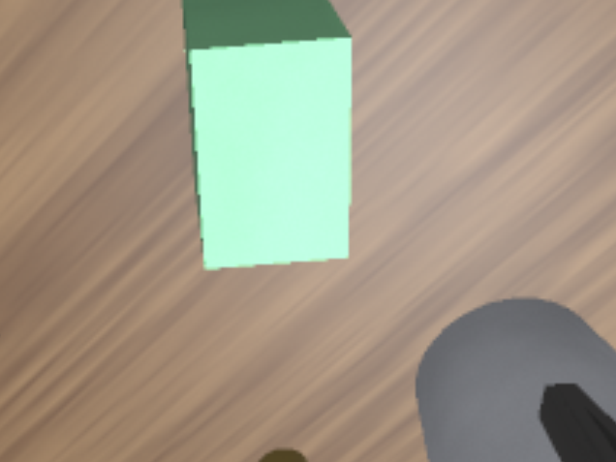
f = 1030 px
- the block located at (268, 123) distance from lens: 223 millimetres
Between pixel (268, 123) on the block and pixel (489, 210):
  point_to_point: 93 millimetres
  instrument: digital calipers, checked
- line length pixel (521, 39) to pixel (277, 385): 120 millimetres
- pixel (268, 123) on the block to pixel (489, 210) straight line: 93 millimetres
